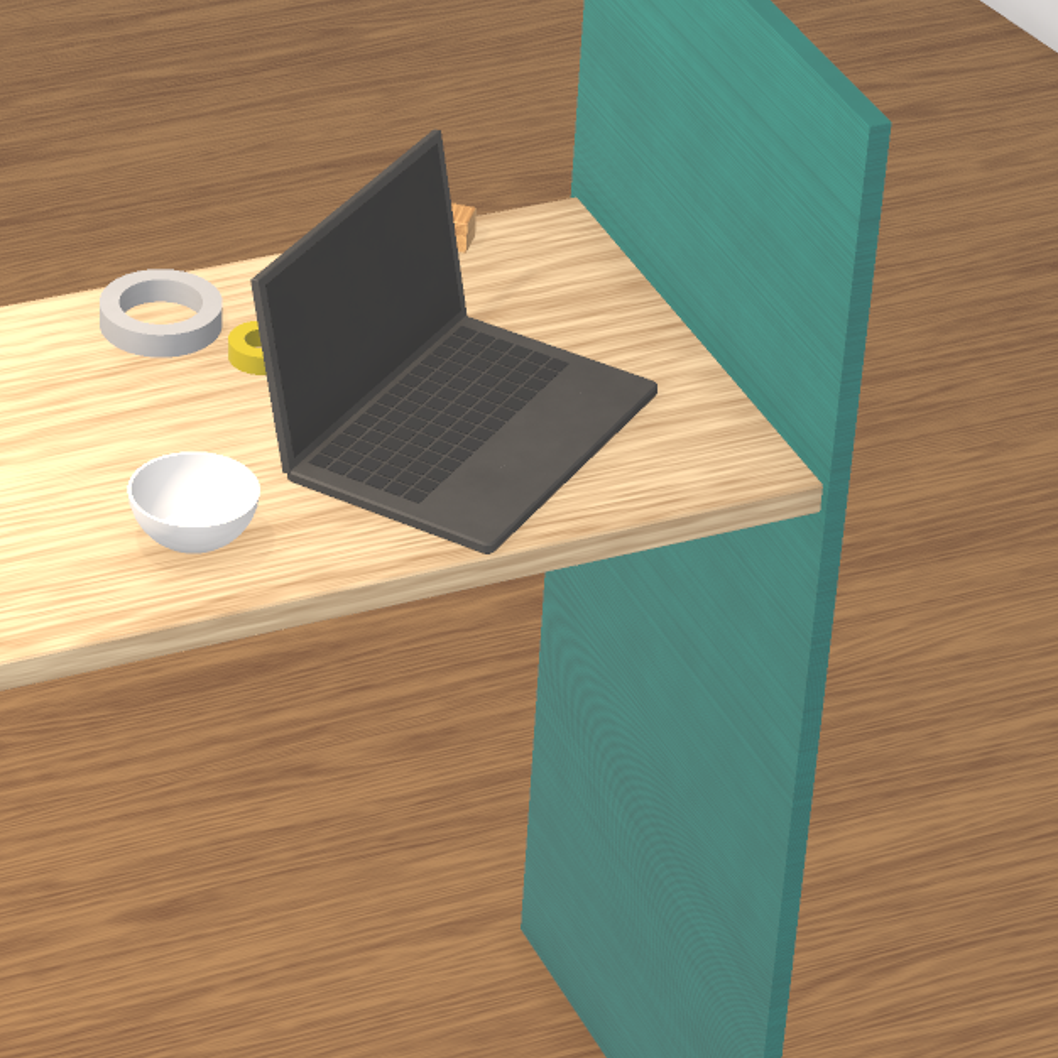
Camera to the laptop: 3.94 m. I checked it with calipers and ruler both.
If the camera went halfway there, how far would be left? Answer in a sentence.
That would be 1.97 m.
